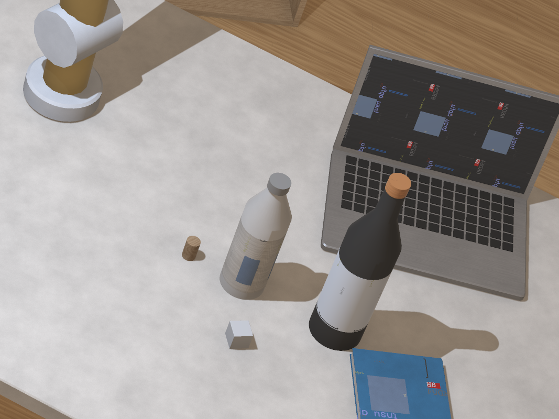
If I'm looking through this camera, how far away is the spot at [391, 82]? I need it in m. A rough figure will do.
Around 3 metres.
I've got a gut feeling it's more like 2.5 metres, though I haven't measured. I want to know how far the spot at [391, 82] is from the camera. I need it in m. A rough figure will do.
It's 3 metres away.
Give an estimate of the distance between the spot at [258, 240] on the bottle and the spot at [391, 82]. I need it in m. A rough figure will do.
About 0.4 metres.
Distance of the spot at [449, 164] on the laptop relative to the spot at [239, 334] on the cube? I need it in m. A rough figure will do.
approx 0.5 metres
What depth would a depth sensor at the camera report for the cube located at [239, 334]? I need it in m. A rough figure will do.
Approximately 2.8 metres.
